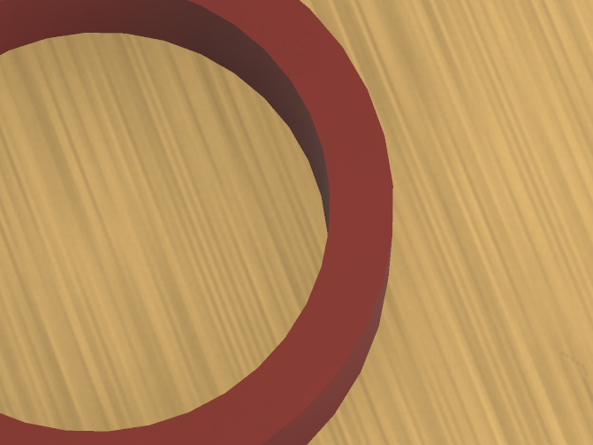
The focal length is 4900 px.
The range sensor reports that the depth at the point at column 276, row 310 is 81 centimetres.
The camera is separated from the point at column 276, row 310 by 81 centimetres.
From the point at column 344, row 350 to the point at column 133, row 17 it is 7.3 centimetres.
